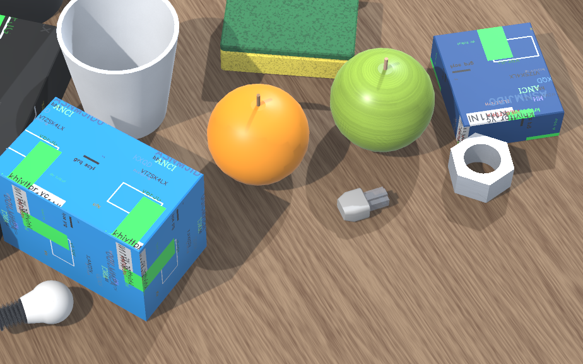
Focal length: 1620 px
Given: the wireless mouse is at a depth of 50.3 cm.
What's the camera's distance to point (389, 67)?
106.8 cm
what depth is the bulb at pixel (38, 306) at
100.3 cm
